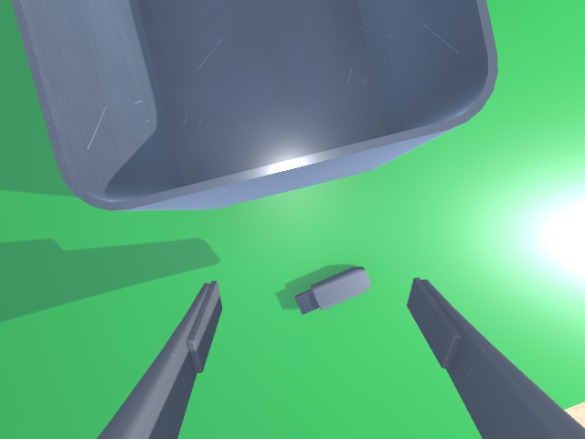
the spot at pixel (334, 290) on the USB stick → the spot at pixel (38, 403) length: 217 mm.
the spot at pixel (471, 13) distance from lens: 75 mm.
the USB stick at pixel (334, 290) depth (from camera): 153 mm.
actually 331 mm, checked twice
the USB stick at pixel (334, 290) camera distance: 331 mm.
